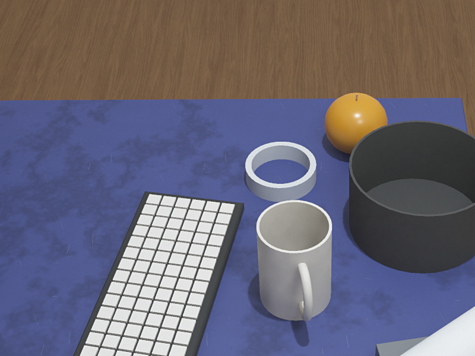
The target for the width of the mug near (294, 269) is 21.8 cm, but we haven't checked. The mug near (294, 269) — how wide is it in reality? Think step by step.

Distance ~ 109.0 cm
Endpoints: (258, 260), (331, 260)
Apparent size = 331 - 258 = 73 px
Focal length ~ 1000 px
True size = distance * apparent size / focal length = 109.0 * 73 / 1000 = 8.0 cm
